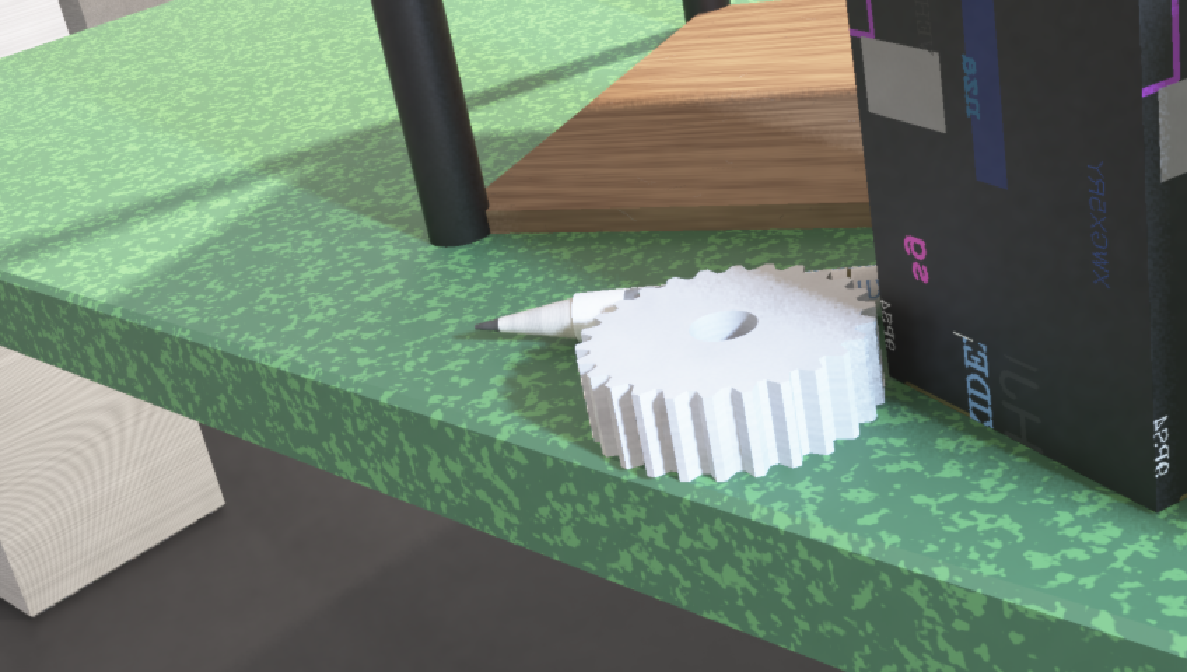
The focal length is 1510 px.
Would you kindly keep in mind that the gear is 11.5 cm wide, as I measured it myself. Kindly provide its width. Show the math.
True size = 11.5 cm (as stated)
So the width is 11.5 cm.
